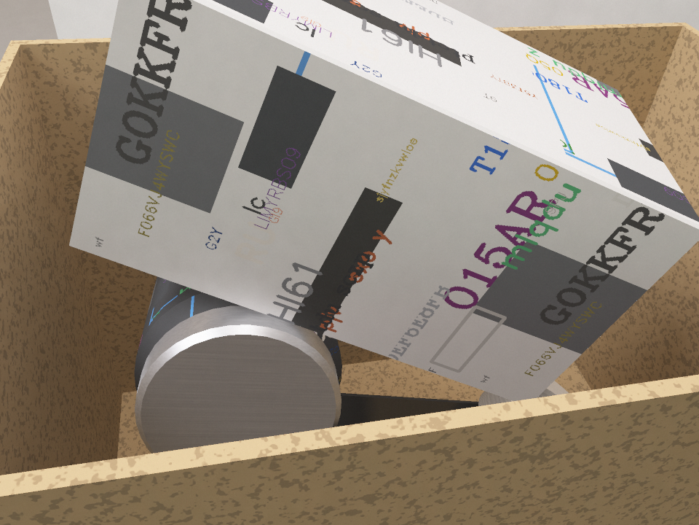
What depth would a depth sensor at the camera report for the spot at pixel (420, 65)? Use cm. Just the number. 15.9
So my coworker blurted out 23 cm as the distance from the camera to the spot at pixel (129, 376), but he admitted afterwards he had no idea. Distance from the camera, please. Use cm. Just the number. 38
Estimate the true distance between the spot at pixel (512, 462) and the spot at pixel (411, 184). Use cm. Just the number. 6.9
